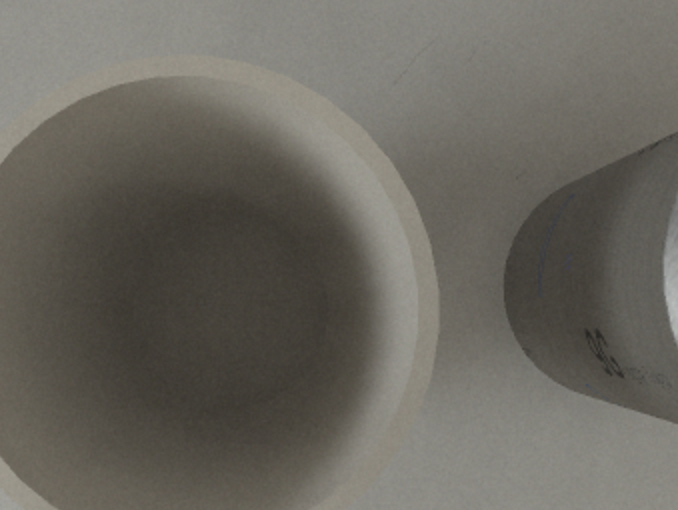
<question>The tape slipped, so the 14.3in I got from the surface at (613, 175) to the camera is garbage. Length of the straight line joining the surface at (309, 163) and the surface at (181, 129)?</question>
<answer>About 0.9in apart.</answer>
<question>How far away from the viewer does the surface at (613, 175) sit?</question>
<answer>I'd estimate 8.3in.</answer>
